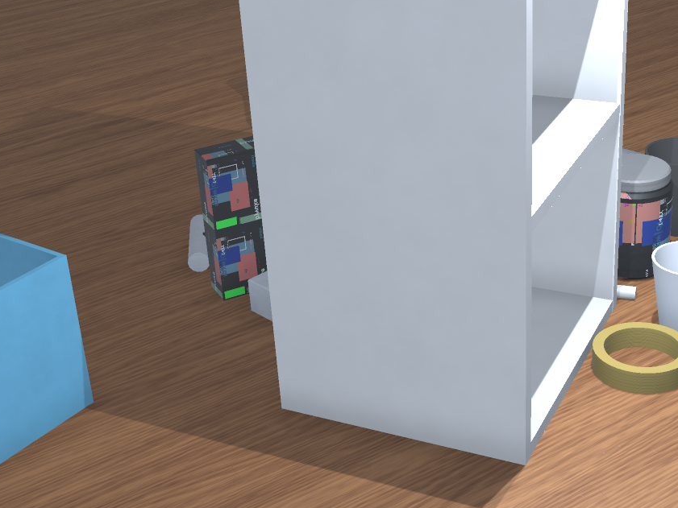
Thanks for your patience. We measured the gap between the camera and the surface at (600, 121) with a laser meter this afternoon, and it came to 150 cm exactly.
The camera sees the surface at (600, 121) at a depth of 150 cm.
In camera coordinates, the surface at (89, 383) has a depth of 156.2 cm.
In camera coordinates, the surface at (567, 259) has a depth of 168.8 cm.
